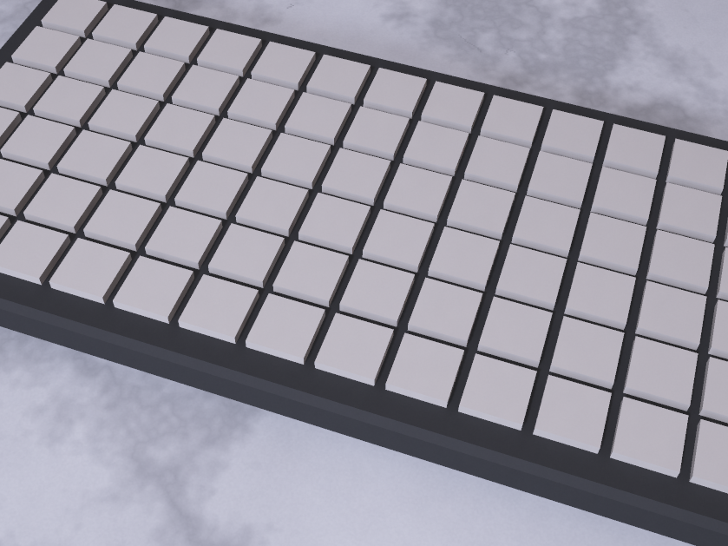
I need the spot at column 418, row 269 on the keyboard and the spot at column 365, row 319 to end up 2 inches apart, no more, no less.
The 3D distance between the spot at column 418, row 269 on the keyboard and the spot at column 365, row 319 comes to 1 inch.
